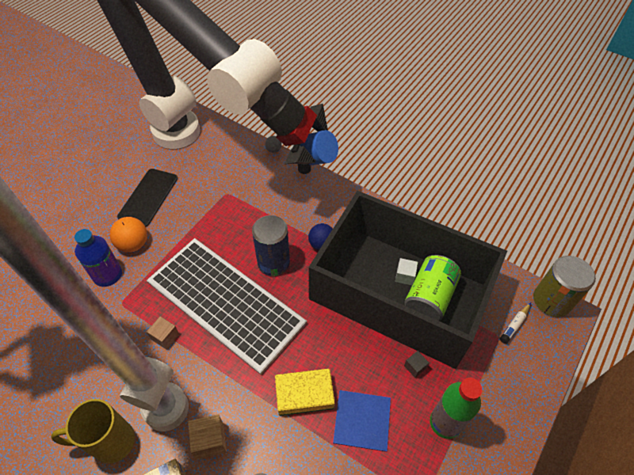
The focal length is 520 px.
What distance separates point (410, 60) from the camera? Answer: 102.5 inches
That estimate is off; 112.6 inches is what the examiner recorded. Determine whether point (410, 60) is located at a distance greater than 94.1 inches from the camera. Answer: yes
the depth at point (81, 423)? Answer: 35 inches
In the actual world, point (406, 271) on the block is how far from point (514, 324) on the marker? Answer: 9.6 inches
